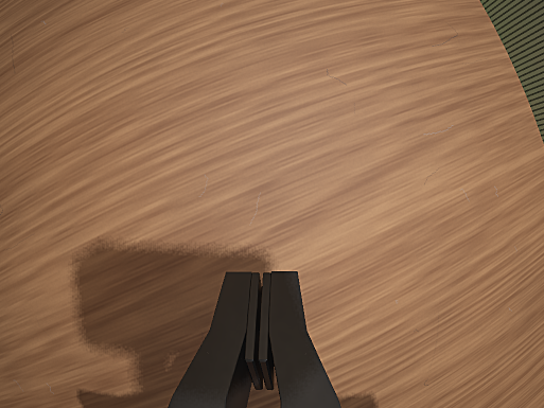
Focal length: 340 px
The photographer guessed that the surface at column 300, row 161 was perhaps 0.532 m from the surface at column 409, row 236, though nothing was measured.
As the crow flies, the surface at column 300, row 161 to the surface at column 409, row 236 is 0.049 m.
